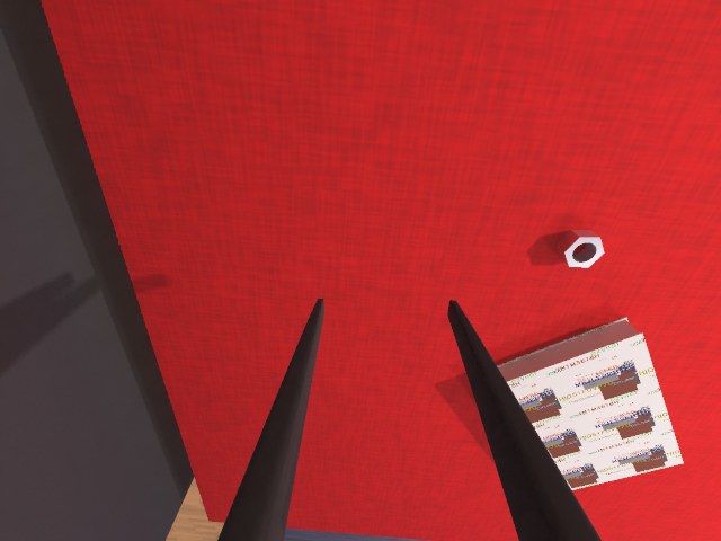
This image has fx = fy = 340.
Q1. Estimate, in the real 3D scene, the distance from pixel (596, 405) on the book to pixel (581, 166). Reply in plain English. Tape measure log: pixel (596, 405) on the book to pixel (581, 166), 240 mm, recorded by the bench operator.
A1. 240 mm, as you mentioned.

